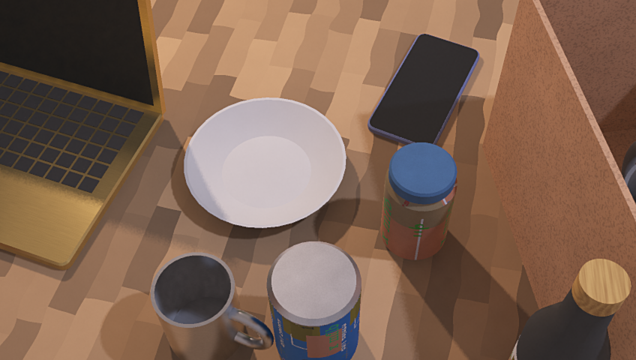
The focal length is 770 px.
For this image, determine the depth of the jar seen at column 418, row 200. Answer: 64 centimetres from the camera.
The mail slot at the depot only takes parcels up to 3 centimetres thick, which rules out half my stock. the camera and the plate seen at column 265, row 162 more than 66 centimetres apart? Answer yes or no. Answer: Yes
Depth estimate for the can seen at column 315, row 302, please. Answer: The can seen at column 315, row 302 sits about 58 centimetres away.
